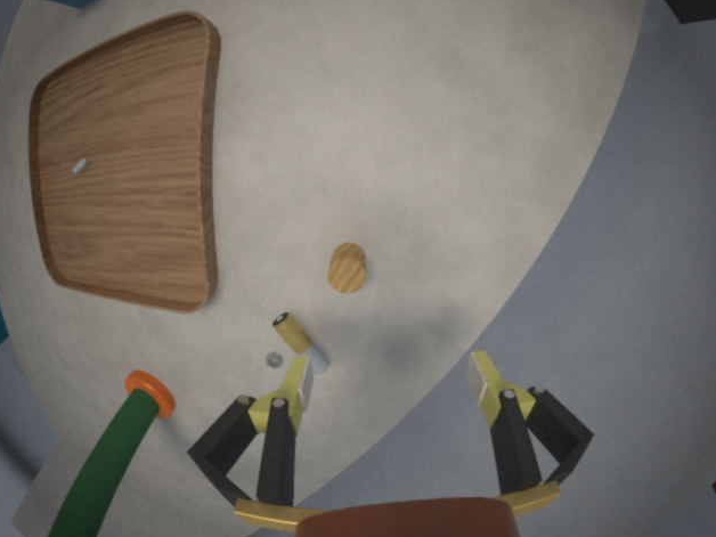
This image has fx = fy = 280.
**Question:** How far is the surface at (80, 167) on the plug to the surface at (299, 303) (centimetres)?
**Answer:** Around 29.6 centimetres, point to point.

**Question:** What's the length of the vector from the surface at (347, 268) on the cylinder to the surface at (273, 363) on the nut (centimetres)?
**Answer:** Straight line: 15.6 centimetres.

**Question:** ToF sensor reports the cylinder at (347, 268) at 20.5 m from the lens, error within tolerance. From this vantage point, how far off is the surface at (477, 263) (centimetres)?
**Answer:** 24.4 centimetres from the camera.

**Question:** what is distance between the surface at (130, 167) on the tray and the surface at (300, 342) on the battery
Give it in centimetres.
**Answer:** approx 24.5 centimetres

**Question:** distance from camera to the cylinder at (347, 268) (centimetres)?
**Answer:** I think there's been a mix-up: it looks like 20.5 centimetres, not 20.5 m.

